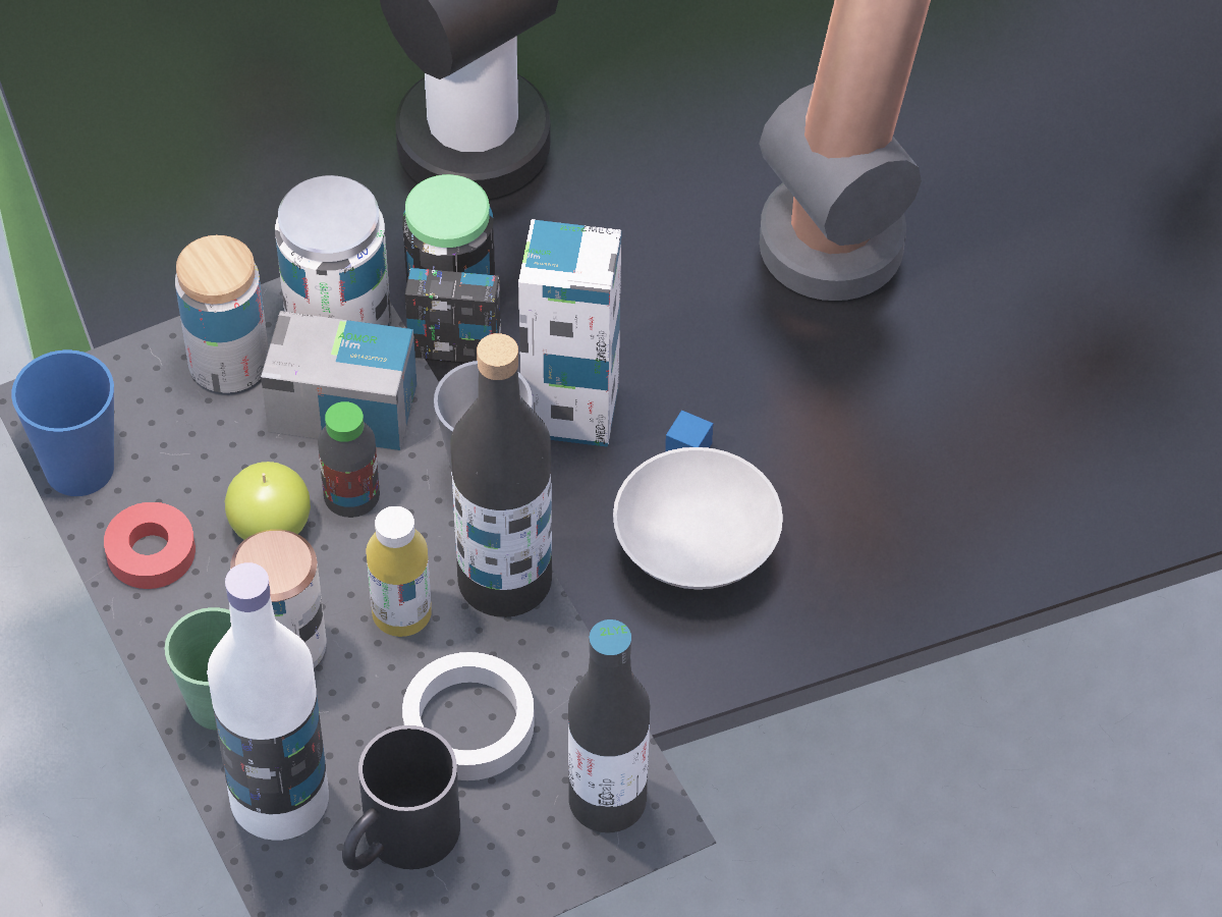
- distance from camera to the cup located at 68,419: 2.64 m.
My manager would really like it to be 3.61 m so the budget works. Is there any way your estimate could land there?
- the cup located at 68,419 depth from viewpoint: 2.64 m.
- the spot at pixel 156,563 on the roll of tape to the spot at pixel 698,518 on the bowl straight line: 0.44 m.
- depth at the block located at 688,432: 2.64 m.
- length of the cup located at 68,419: 0.12 m.
